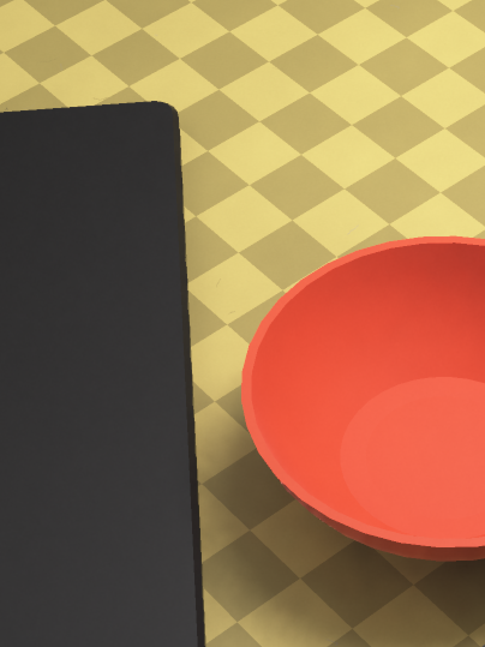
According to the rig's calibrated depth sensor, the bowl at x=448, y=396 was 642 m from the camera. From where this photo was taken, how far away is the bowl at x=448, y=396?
About 642 millimeters, going by the photo. Is 642 m a typo?
